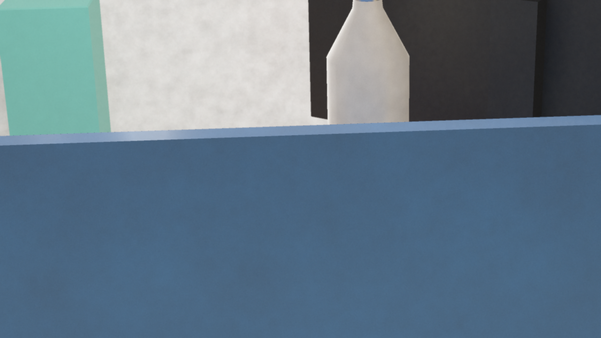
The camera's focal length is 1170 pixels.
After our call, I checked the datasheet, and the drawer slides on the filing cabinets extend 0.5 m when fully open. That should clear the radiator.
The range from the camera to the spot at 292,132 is 0.788 m.
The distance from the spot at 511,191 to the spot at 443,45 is 0.593 m.
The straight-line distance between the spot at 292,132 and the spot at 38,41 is 2.47 m.
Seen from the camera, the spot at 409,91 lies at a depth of 1.419 m.
